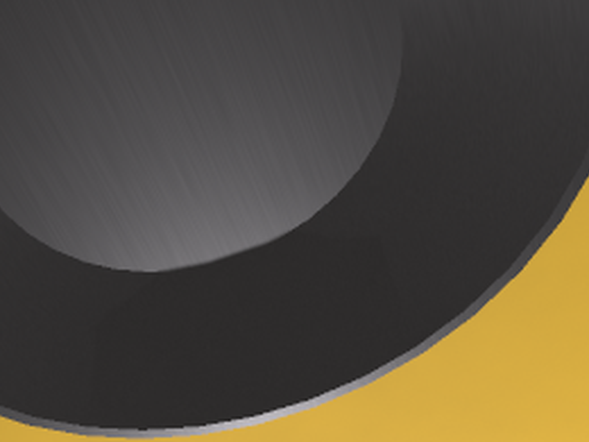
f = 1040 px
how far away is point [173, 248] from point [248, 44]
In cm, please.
approx. 5.1 centimeters
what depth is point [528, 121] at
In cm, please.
approx. 22.5 centimeters
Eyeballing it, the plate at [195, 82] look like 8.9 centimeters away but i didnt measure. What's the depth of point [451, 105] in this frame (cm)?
approx. 22.9 centimeters
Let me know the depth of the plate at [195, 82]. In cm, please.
approx. 21.5 centimeters
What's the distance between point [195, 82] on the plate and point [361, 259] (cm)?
approx. 5.9 centimeters
